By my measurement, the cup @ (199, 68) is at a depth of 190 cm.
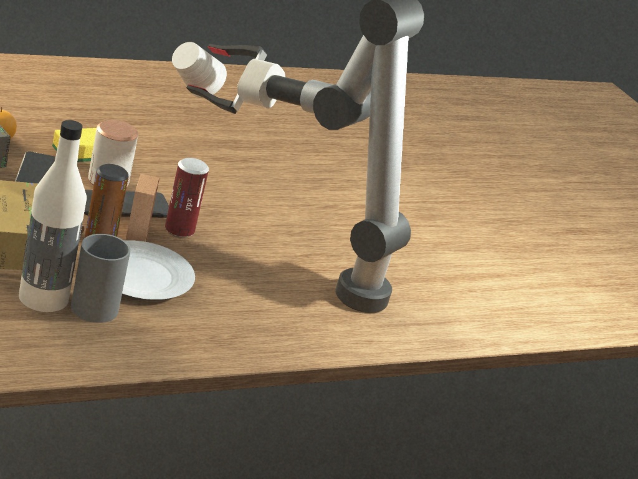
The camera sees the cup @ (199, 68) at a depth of 190 cm.
